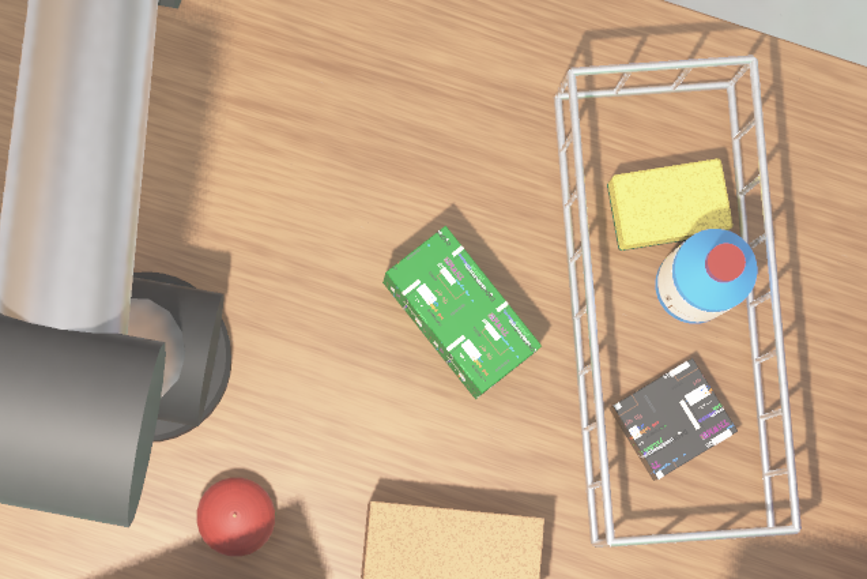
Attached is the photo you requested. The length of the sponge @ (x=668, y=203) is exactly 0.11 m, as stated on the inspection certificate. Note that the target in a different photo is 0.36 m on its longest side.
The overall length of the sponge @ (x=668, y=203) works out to 0.11 m.
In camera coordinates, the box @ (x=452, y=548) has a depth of 2.01 m.
